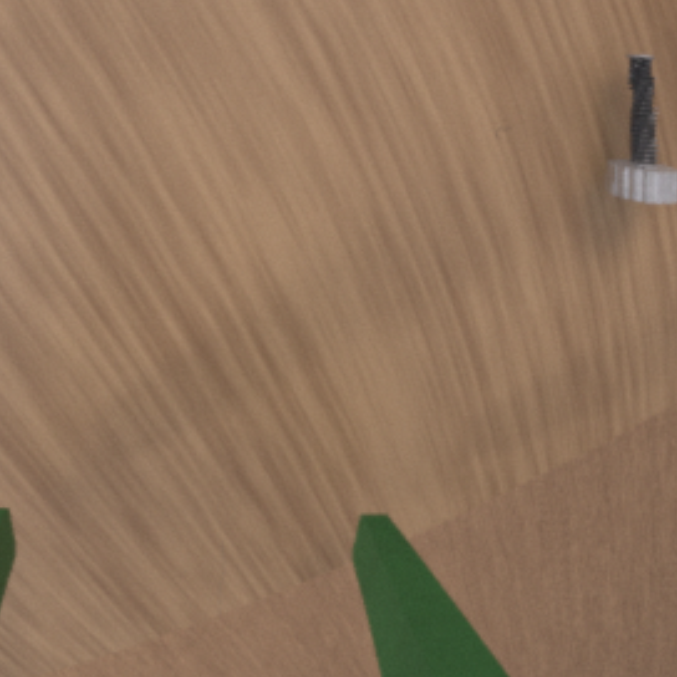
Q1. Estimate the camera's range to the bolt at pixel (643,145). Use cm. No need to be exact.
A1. 13

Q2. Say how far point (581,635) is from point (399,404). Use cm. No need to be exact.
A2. 163

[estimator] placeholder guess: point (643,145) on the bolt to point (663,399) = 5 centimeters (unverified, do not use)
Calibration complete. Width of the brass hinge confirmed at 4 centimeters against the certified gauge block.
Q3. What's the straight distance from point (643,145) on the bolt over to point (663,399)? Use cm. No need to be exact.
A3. 9

